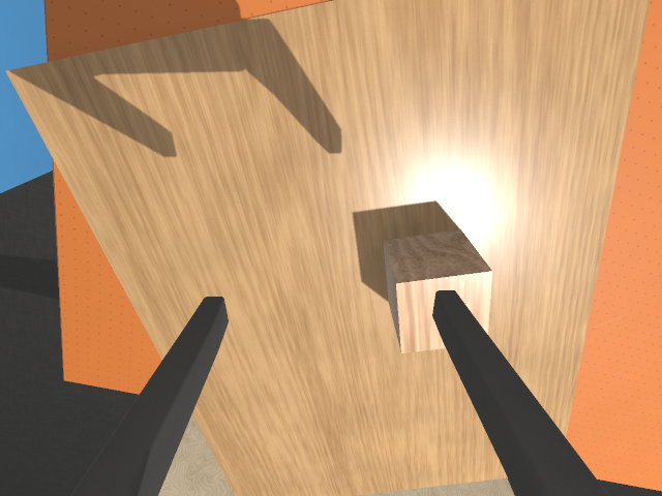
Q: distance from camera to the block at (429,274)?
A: Around 210 mm
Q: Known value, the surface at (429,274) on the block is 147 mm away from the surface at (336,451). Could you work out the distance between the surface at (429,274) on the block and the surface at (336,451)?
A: 147 mm
